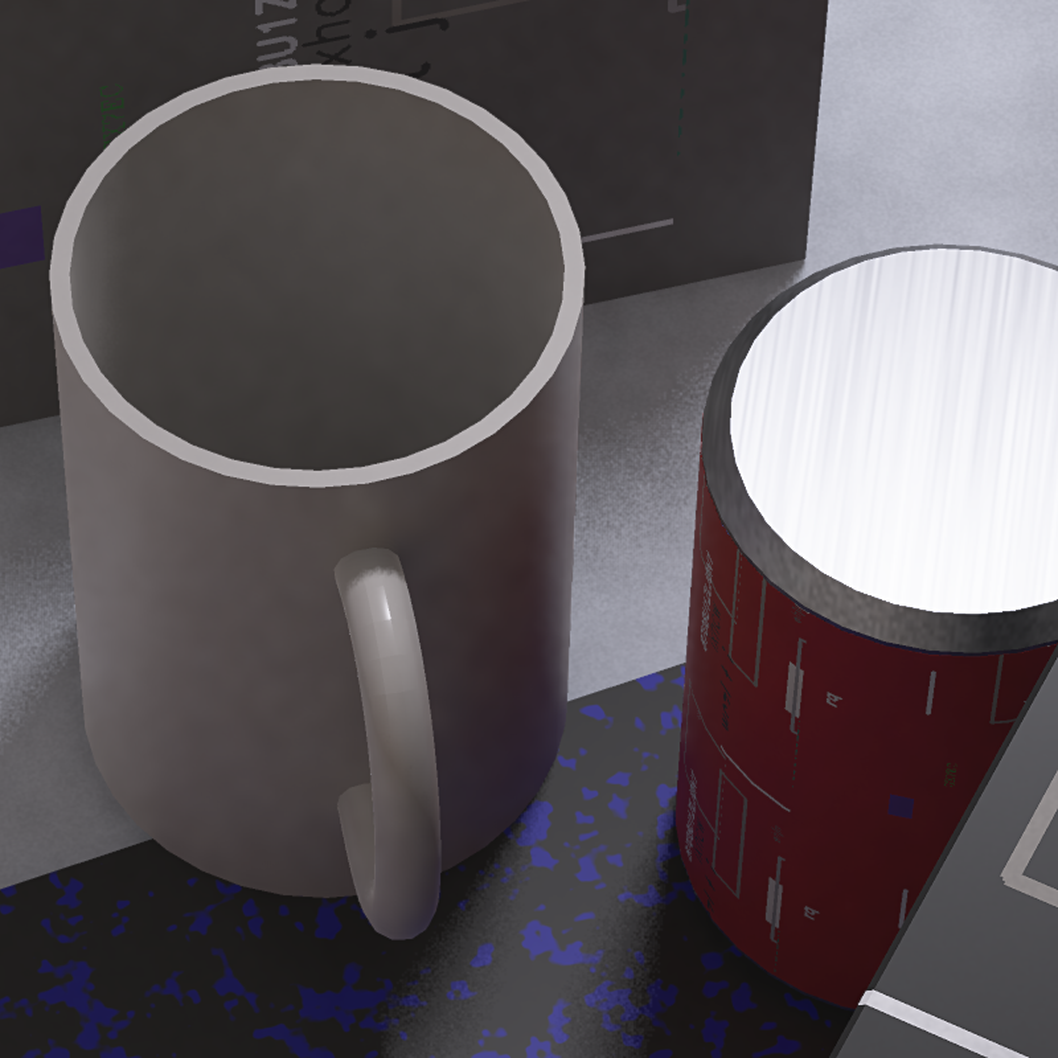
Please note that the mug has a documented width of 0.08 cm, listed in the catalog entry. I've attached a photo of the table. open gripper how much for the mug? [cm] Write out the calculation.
0.08 cm can't be right, so I'll go by the picture.
Distance ≈ 91.5 cm
Edge pixels: (67, 490), (574, 510)
Size in pixels = sqrt((574 - 67)^2 + (510 - 490)^2) = 507 px
Focal length ≈ 6010 px
True size = distance * size in pixels / focal length = 91.5 * 507 / 6010 = 7.7 cm
